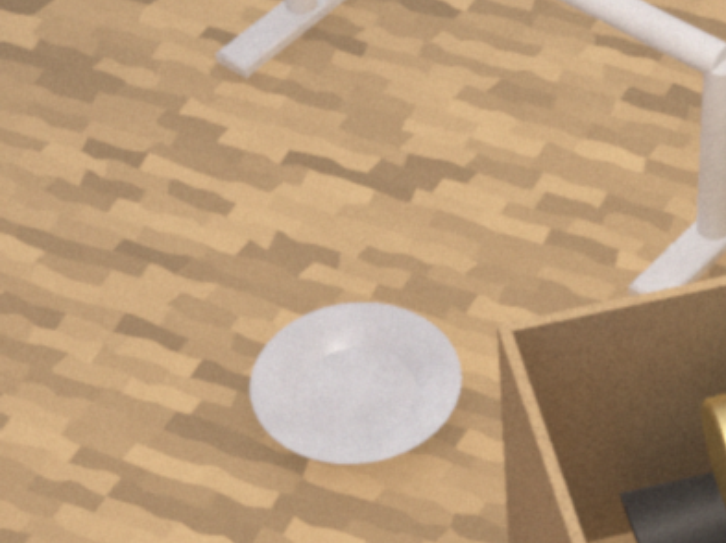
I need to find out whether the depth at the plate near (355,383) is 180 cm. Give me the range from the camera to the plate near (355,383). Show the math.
Actual size ≈ 13.9 cm
Edges: (252, 383), (460, 383)
Size in the image = 460 - 252 = 208 px
Focal length ≈ 2340 px
Depth = focal length × actual size / size in the image = 2340 × 13.9 / 208 = 156.4 cm
